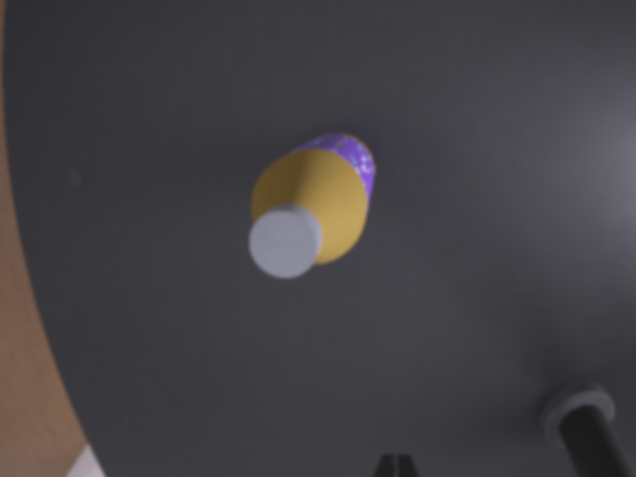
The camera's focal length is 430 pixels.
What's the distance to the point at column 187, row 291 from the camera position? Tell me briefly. Roughly 16.6 in from the viewpoint.
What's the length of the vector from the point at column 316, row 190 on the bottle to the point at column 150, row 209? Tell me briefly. I'd say 10 in.
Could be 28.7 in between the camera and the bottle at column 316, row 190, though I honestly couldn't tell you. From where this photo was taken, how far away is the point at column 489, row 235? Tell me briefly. Around 14.1 in.
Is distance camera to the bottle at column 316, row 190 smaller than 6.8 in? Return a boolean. False
